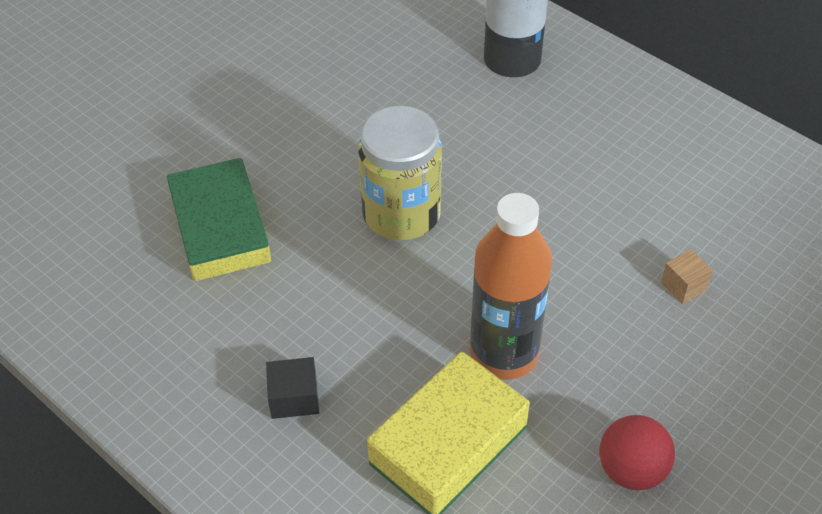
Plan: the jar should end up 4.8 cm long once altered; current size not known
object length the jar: 12 cm
